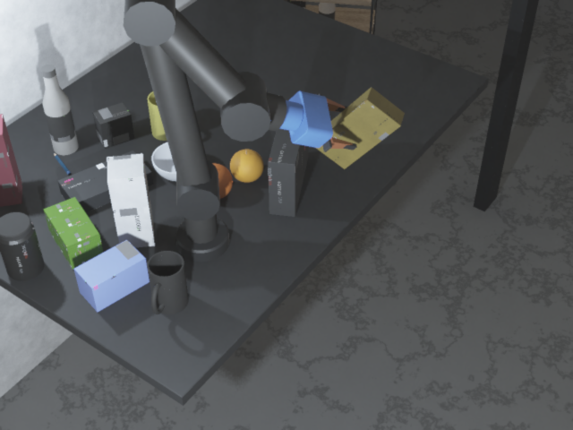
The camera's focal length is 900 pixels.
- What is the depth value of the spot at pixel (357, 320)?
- roughly 2.95 m
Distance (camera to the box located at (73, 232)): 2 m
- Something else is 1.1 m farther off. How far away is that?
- 3.1 m
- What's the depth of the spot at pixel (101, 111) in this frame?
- roughly 2.3 m
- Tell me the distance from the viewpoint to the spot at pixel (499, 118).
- roughly 3.2 m
